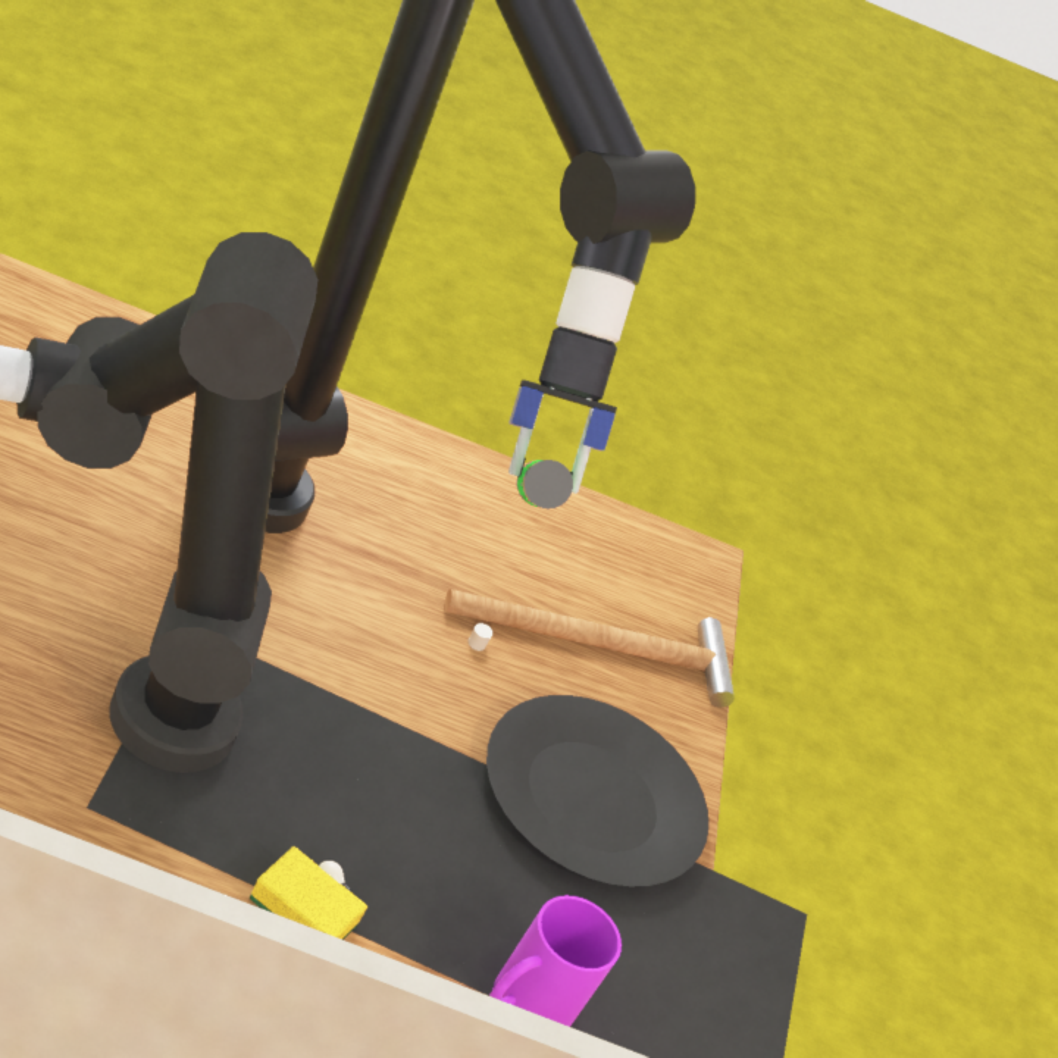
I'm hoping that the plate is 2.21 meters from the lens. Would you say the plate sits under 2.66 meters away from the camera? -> yes
